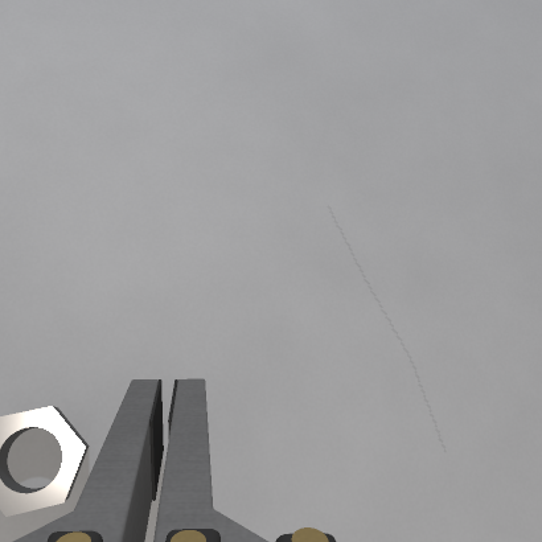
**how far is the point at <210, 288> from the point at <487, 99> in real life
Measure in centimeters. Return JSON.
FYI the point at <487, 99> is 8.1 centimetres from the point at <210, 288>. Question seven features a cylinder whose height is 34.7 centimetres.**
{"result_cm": 8.1}

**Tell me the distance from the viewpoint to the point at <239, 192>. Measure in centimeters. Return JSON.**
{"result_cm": 10.9}

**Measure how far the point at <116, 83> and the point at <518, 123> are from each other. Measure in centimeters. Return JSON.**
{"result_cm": 9.2}

